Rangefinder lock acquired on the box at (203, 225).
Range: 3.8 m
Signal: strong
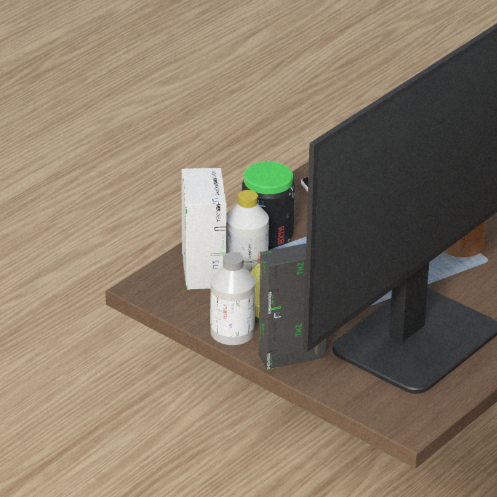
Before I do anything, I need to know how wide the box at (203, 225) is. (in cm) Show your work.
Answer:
Distance ≈ 380.0 cm (your figure)
Edge pixels: (182, 228), (225, 228)
Size in the image = 225 - 182 = 43 px
Focal length ≈ 2170 px
Real size = distance · size in the image / focal length = 380.0 · 43 / 2170 = 7.5 cm
